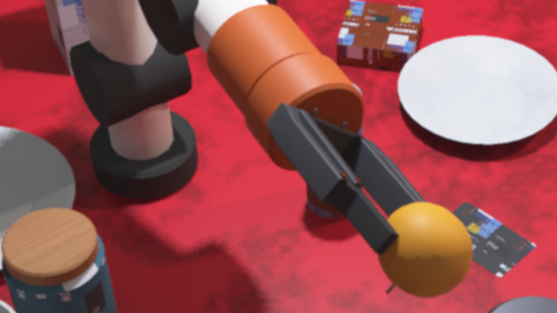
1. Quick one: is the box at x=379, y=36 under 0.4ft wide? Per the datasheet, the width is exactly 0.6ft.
no
